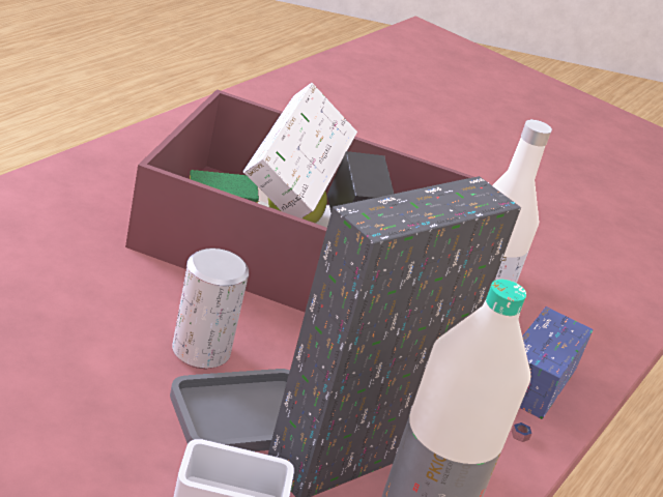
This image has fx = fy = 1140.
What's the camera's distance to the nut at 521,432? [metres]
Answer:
1.276 m
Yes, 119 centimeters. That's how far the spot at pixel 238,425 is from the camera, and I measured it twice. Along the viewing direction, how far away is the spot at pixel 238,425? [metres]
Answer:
1.19 m
